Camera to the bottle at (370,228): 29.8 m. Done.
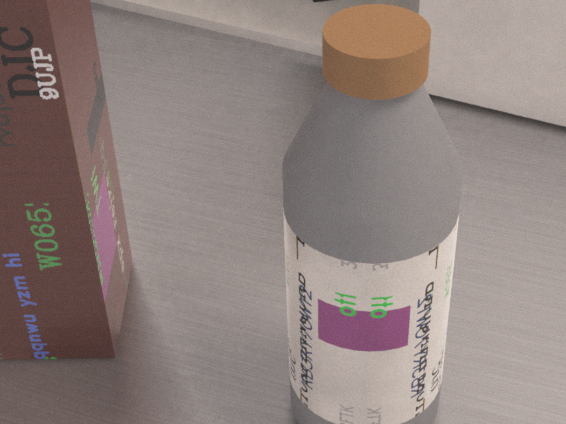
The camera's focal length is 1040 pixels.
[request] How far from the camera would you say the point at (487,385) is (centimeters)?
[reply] 38.9 cm
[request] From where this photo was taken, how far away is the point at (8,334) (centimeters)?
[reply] 39.6 cm
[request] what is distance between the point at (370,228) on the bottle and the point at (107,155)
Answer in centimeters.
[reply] 13.6 cm
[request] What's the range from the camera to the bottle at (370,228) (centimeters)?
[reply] I think there's been a mix-up: it looks like 29.8 cm, not 29.8 m.
